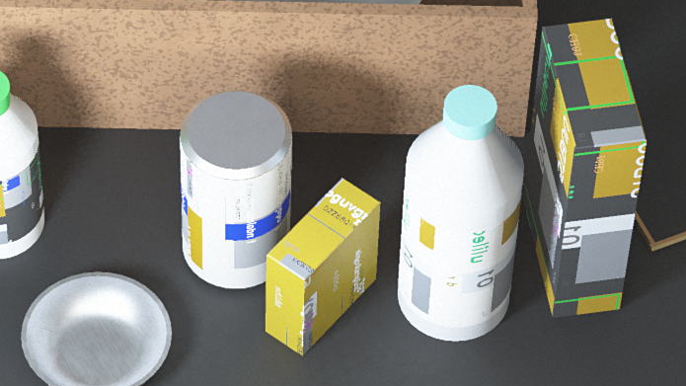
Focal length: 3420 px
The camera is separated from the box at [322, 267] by 201 cm.
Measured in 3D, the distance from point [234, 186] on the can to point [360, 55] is 15 cm.
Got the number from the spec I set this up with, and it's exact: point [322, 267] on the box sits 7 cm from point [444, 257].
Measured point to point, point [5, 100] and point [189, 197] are 12 cm apart.
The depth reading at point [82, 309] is 201 cm.
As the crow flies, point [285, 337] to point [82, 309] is 12 cm.
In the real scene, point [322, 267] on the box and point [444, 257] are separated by 7 cm, point to point.
